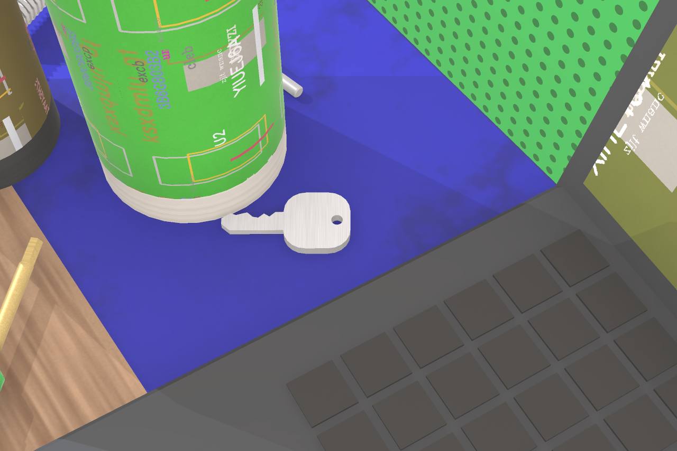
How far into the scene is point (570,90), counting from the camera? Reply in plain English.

I'd say 715 millimeters.

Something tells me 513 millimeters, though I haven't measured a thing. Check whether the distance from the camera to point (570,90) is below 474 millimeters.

nope

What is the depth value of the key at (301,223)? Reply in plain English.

Roughly 341 millimeters from the viewpoint.

